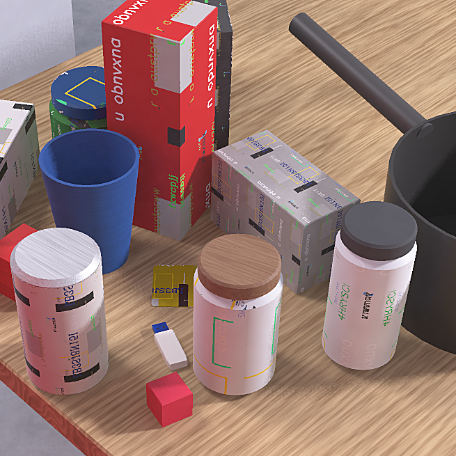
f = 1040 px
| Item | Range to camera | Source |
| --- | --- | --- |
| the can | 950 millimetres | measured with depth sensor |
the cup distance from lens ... 1077 millimetres
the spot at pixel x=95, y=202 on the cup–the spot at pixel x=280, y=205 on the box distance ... 195 millimetres
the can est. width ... 81 millimetres
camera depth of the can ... 950 millimetres
